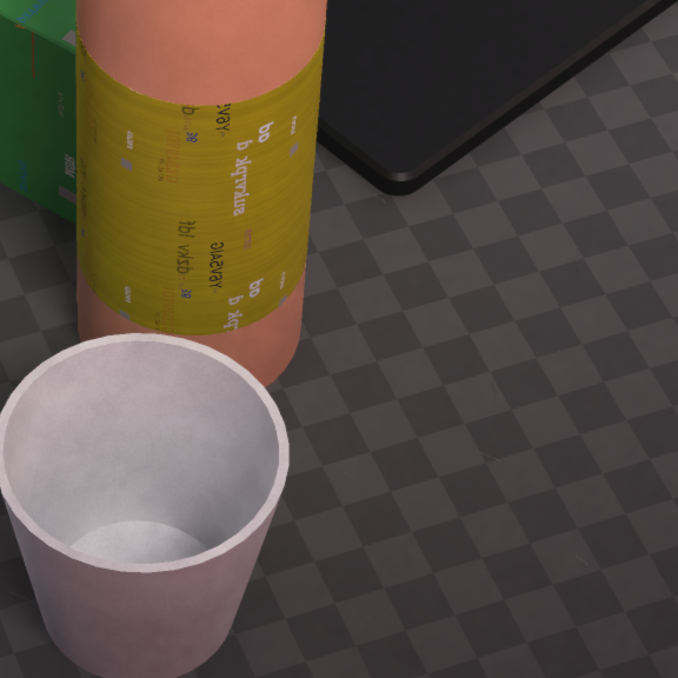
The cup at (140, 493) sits 103.3 centimetres from the camera.
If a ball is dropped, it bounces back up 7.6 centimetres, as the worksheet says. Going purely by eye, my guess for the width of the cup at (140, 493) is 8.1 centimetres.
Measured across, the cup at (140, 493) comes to 8.4 centimetres.
